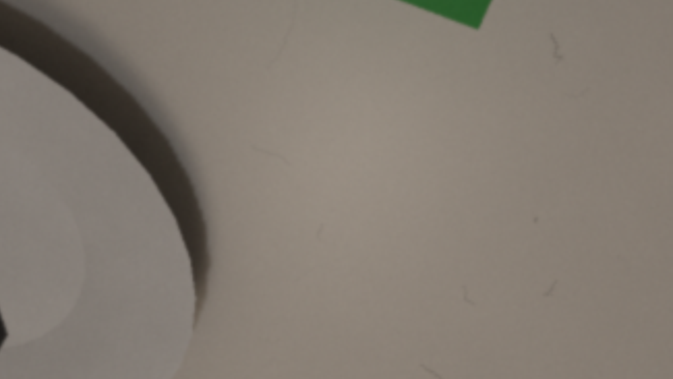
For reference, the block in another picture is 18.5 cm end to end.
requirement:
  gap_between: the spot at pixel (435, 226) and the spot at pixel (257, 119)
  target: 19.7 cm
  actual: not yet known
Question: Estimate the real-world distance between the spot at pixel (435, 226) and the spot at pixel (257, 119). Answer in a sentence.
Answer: The distance is about 6.6 cm.

